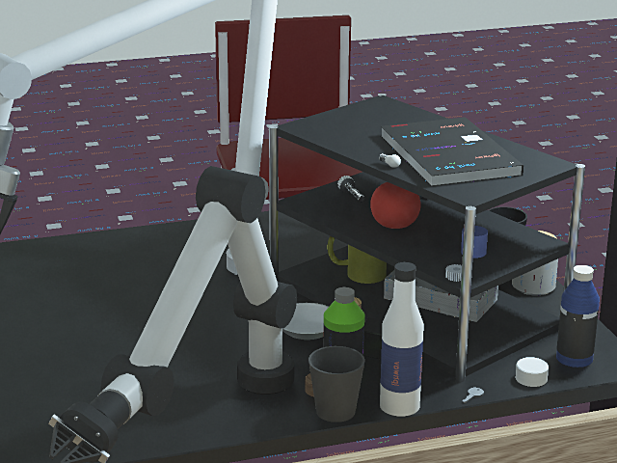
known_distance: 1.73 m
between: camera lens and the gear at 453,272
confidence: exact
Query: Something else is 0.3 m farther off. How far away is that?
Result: 2.03 m
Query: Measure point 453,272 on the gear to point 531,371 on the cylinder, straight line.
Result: About 0.16 m
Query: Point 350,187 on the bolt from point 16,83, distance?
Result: About 0.53 m
